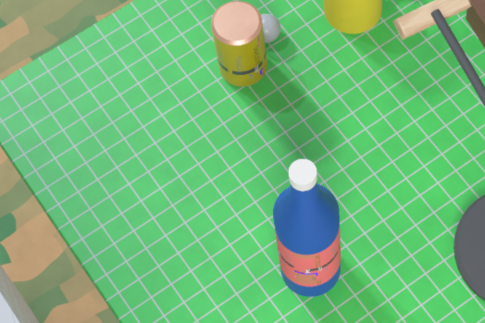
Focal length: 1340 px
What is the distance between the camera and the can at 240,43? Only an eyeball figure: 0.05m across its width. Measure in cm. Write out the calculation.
Actual size ≈ 6.4 cm
Endpoints: (215, 47), (264, 40)
Apparent size = sqrt((264 - 215)^2 + (47 - 40)^2) = 49 px
Distance from the camera = focal length * actual size / apparent size = 1340 * 6.4 / 49 = 175.0 cm
